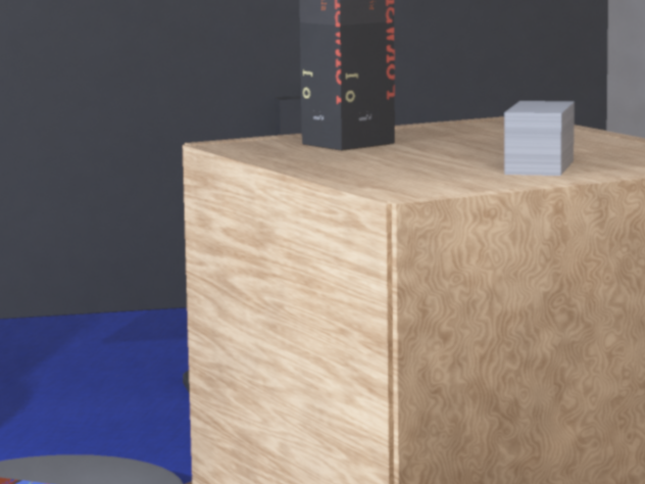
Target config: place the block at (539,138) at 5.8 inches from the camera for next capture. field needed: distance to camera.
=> 47.5 inches
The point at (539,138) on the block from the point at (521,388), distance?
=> 6 inches
